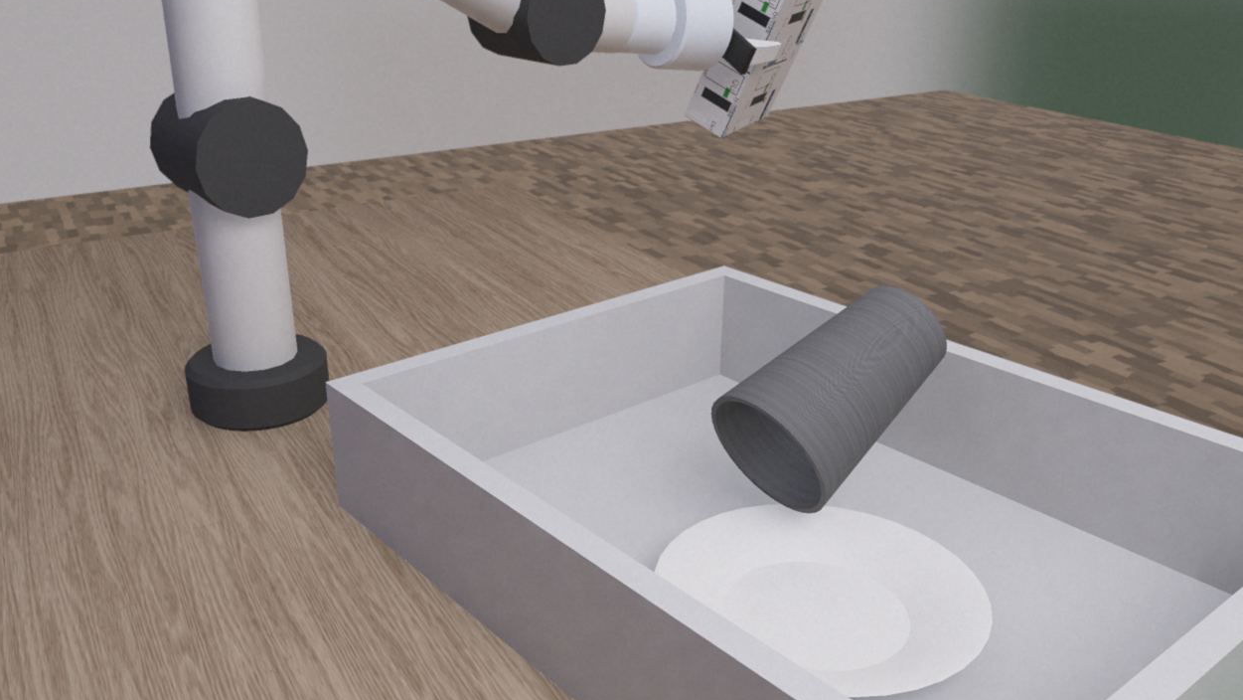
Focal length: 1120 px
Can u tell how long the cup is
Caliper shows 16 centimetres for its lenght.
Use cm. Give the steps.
Real size ~ 16.0 cm, as given
So the length is 16.0 cm.
